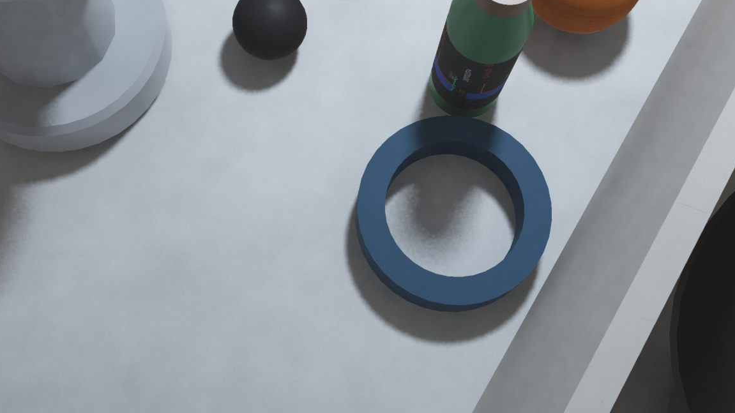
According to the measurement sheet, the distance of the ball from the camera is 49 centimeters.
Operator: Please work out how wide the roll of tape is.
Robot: Roughly 9.7 centimeters
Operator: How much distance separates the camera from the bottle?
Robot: Roughly 42.8 centimeters
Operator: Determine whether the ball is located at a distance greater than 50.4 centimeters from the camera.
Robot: No
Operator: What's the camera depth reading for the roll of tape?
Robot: Roughly 49.6 centimeters
